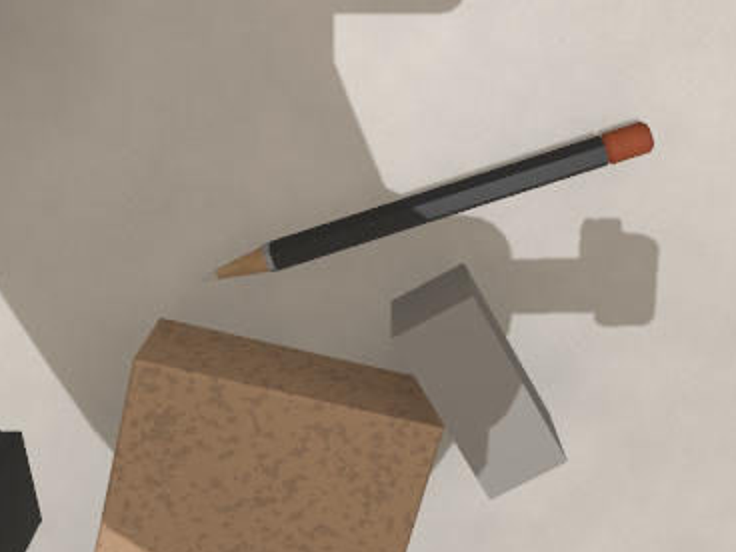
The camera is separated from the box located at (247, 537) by 199 millimeters.
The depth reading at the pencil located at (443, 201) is 187 millimeters.
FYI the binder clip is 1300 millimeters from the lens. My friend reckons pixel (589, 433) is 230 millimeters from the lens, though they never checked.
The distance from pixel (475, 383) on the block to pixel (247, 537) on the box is 64 millimeters.
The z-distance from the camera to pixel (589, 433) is 216 millimeters.
